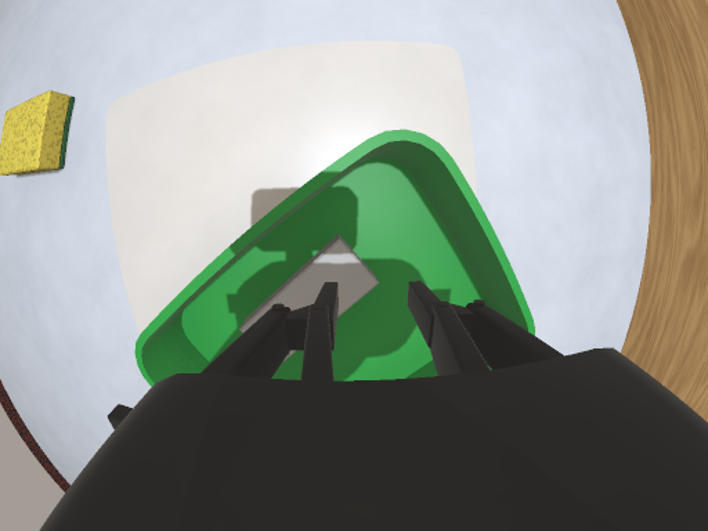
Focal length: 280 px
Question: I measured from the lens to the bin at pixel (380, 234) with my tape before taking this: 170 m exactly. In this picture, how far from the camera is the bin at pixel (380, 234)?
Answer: It looks closer to 173 millimetres, so I'd double-check that 170 m.

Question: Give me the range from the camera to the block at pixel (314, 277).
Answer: ~155 millimetres

